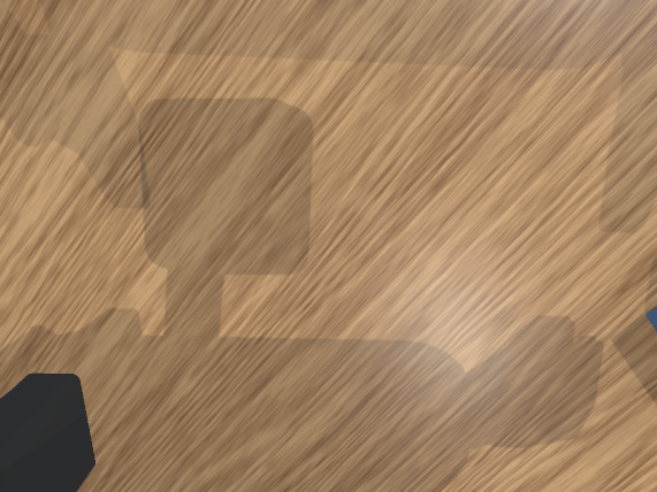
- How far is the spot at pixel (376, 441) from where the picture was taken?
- 17.8 cm
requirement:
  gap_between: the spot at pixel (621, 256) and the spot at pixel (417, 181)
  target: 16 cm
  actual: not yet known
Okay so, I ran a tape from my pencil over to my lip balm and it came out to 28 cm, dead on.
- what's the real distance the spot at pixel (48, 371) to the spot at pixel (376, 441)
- 10.1 cm
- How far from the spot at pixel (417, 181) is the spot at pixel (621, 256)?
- 5.8 cm
